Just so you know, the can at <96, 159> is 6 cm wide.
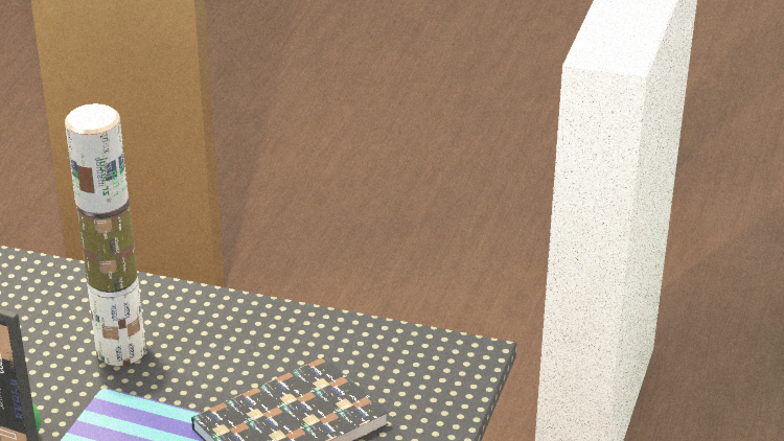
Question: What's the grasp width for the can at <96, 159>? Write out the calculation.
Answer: Physical size = 6.0 cm (from the question)
So the width is 6.0 cm.
